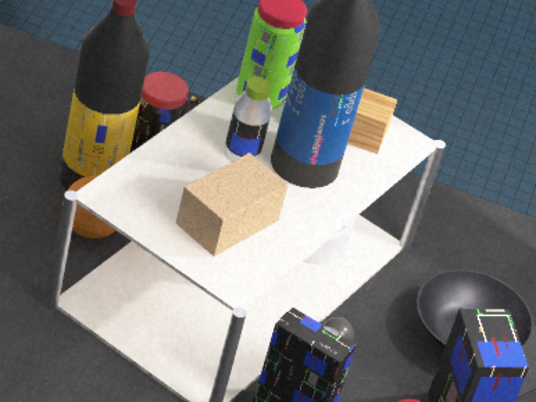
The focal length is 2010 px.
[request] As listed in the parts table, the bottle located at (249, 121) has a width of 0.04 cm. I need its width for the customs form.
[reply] It looks closer to 0.04 meters, so I'd double-check that 0.04 cm.
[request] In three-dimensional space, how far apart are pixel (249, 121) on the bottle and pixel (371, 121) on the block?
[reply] about 0.18 meters
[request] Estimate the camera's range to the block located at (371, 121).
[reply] about 2.54 meters
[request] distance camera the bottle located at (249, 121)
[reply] about 2.46 meters
